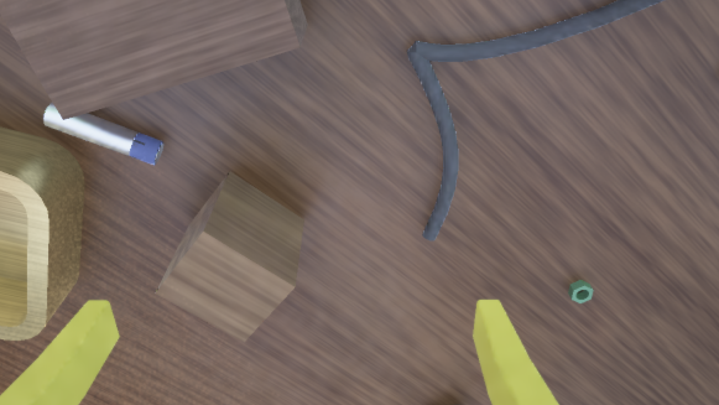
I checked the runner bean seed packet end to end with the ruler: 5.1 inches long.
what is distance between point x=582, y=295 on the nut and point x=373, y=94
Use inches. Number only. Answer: 5.7
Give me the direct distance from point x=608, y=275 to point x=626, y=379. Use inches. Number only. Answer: 3
